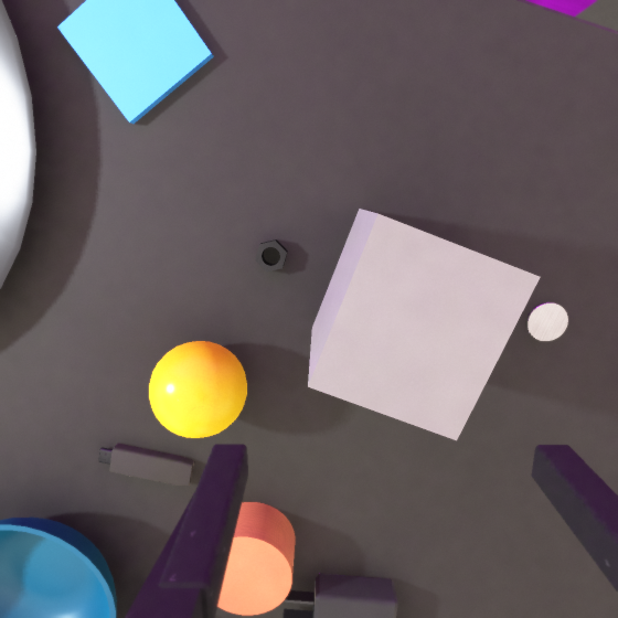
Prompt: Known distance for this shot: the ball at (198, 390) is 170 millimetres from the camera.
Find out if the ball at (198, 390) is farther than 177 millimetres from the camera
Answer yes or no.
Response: no

